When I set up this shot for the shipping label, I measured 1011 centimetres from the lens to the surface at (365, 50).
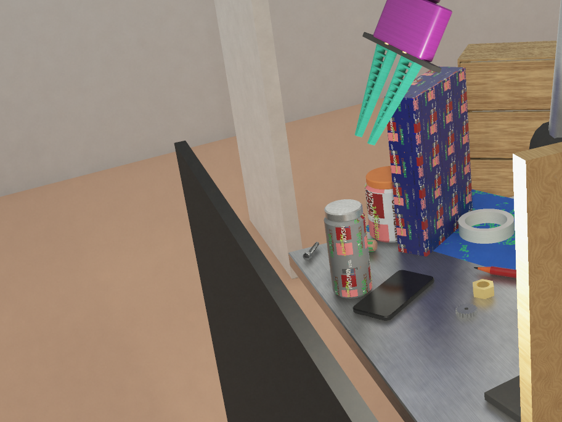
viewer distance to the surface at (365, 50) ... 1011 centimetres.
